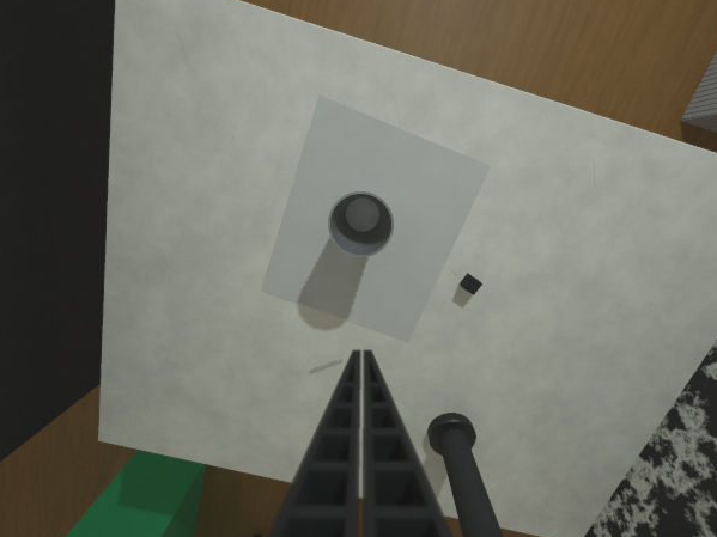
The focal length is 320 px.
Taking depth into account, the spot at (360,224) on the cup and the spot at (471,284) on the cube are 0.201 metres apart.
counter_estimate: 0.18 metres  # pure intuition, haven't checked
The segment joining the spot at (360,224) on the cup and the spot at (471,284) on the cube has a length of 0.201 metres.
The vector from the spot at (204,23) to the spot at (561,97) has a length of 1.176 metres.
